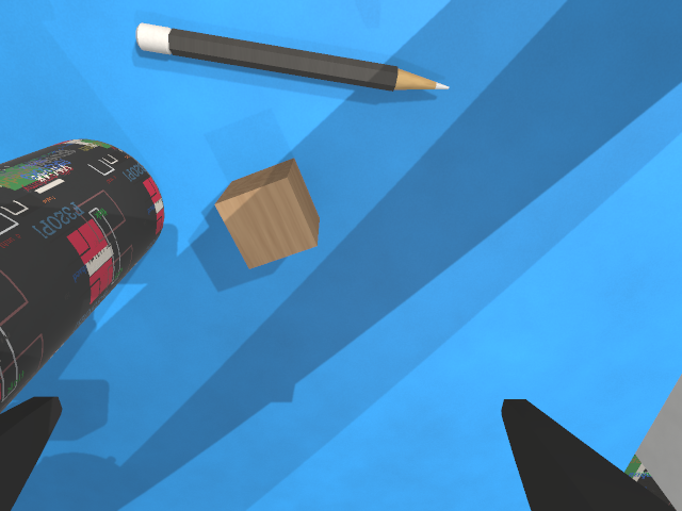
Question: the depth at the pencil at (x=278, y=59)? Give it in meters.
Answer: 0.146 m

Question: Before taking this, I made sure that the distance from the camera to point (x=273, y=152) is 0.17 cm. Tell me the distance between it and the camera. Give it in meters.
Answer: That 0.17 cm doesn't fit this picture. I'd estimate 0.169 m.

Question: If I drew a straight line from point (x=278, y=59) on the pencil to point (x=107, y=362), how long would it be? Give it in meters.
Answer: 0.175 m

